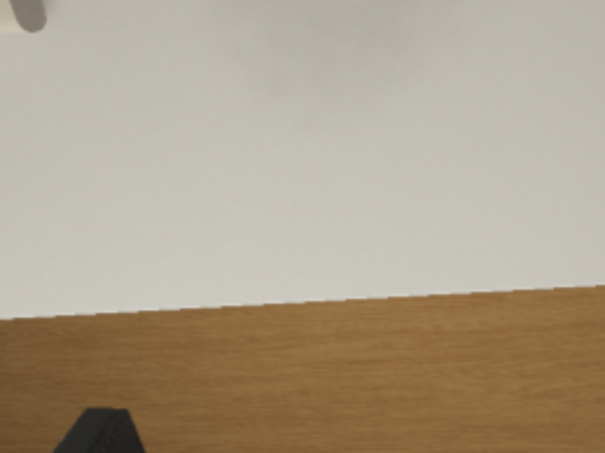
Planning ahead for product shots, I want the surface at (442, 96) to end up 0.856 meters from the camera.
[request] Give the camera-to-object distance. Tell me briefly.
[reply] Around 0.134 meters.
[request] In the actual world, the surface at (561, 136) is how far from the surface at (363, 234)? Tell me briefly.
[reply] Around 0.055 meters.
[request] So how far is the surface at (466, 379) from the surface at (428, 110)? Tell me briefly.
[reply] Roughly 0.957 meters.
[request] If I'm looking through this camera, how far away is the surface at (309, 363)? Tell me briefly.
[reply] Approximately 1.107 meters.
